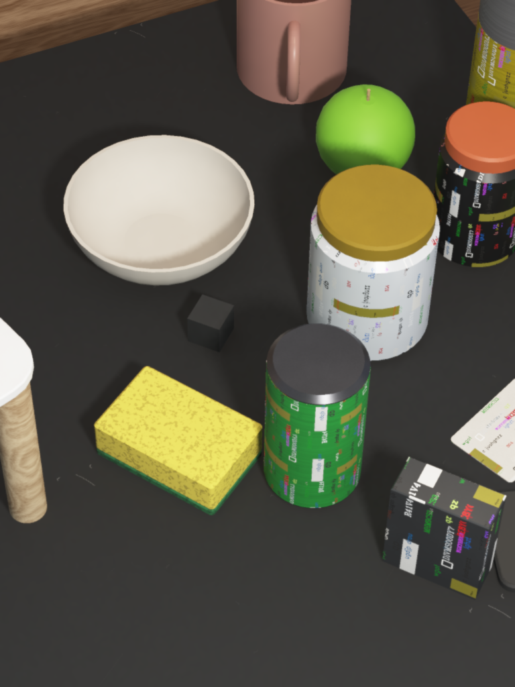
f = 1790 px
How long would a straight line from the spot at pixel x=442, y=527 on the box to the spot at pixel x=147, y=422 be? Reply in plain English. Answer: About 21.8 cm apart.
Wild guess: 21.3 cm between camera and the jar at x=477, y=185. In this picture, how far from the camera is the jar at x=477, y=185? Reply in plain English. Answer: About 127.4 cm from the camera.
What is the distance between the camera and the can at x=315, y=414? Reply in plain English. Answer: The camera is 112 cm from the can at x=315, y=414.
